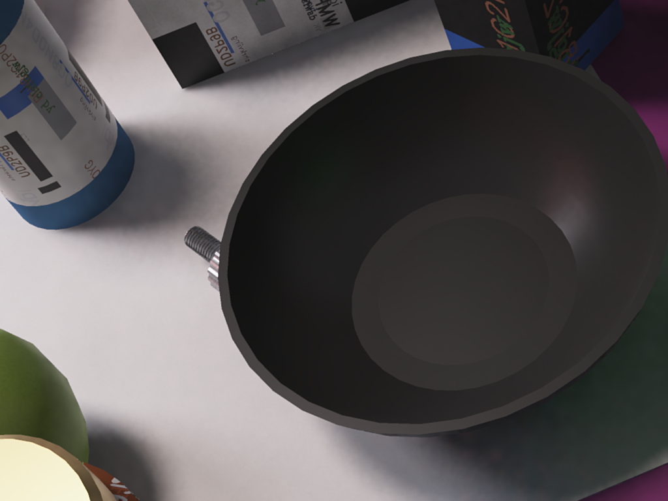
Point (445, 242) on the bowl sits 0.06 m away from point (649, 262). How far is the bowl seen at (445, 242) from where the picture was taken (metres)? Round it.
The depth is 0.31 m.
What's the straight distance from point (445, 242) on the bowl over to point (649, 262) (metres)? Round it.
I get 0.06 m.
